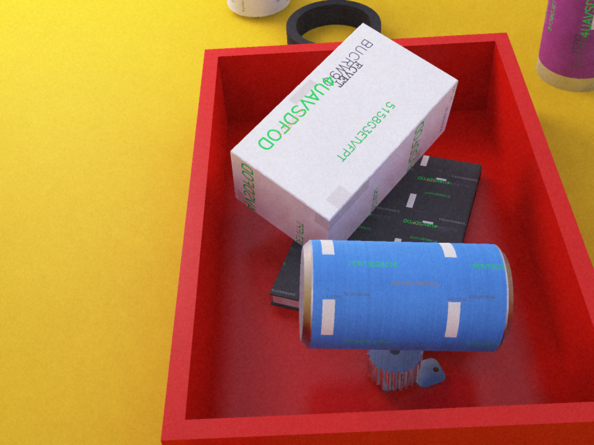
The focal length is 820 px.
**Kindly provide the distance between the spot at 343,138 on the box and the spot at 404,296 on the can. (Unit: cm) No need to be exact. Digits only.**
15

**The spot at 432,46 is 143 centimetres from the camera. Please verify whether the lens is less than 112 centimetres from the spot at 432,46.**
no

